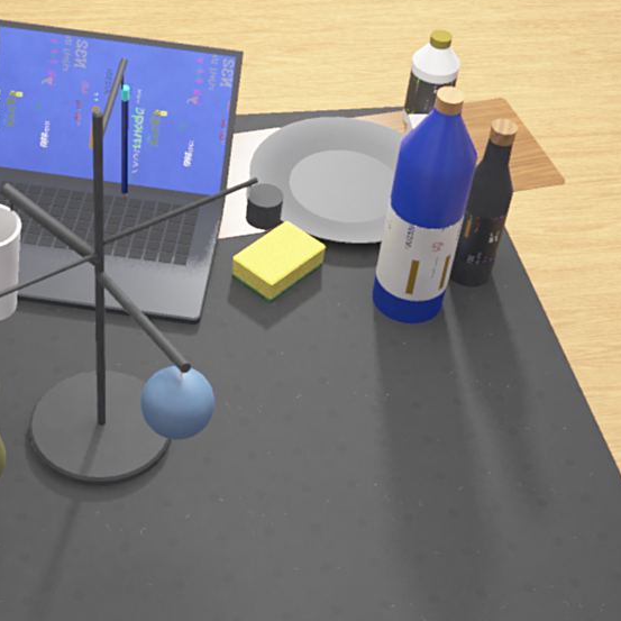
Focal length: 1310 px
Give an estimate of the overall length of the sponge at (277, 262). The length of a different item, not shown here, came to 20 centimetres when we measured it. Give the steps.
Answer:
Distance from the camera ≈ 163.5 cm
Opposite edges: (244, 286), (311, 237)
Span in the image = sqrt((311 - 244)^2 + (286 - 237)^2) = 83 px
Physical span = distance from the camera * span in the image / focal length = 163.5 * 83 / 1310 = 10.4 cm
